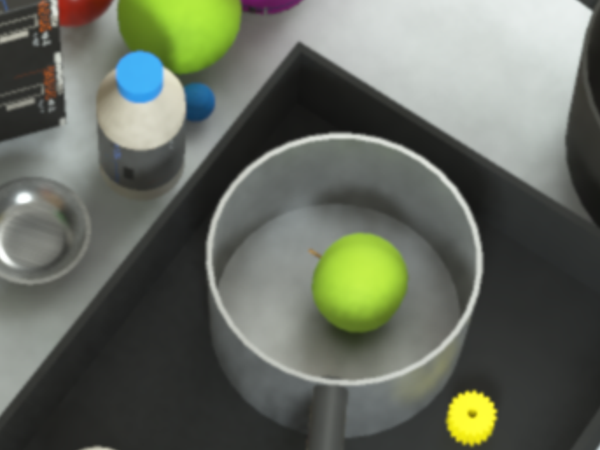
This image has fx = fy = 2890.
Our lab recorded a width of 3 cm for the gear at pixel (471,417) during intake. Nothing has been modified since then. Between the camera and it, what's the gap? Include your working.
True size = 3.0 cm (as stated)
Edge pixels: (448, 418), (494, 418)
Size in pixels = 494 - 448 = 46 px
Distance from the camera = focal length · true size / size in pixels = 2890 · 3.0 / 46 = 188.5 cm
